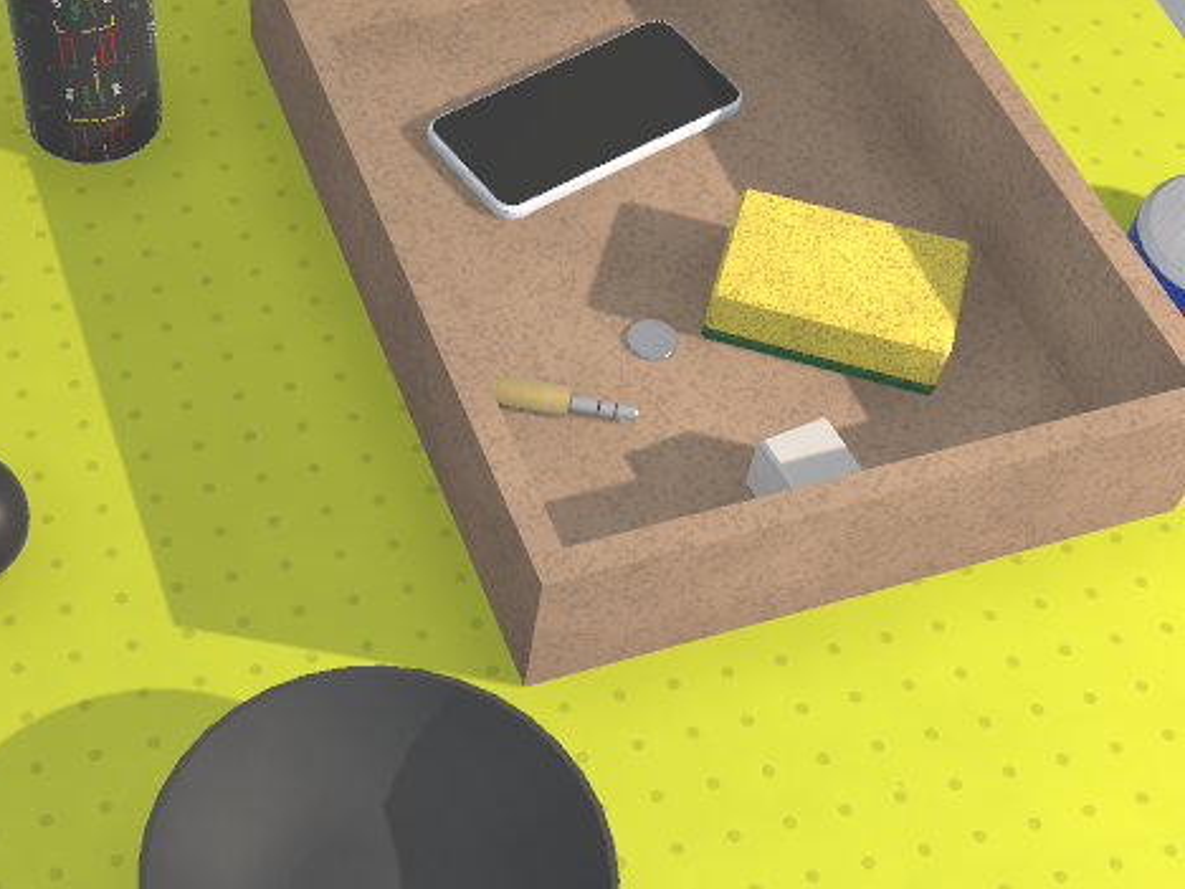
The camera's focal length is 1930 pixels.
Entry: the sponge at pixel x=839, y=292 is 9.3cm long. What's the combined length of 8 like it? 74.4cm.
